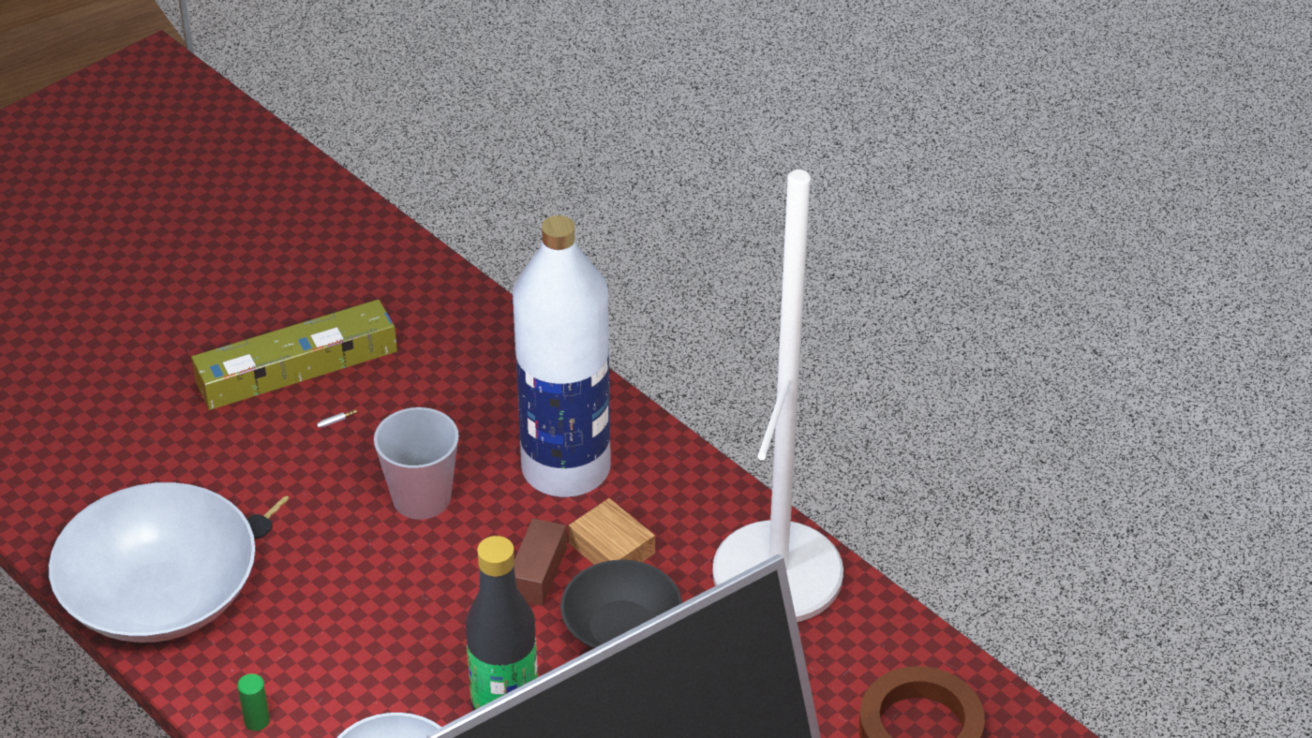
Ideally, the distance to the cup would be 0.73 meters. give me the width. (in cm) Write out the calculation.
Distance from the camera ≈ 239.5 cm
Edge pixels: (379, 458), (453, 467)
Size in pixels = sqrt((453 - 379)^2 + (467 - 458)^2) = 75 px
Focal length ≈ 2530 px
Actual size = distance from the camera * size in pixels / focal length = 239.5 * 75 / 2530 = 7.1 cm
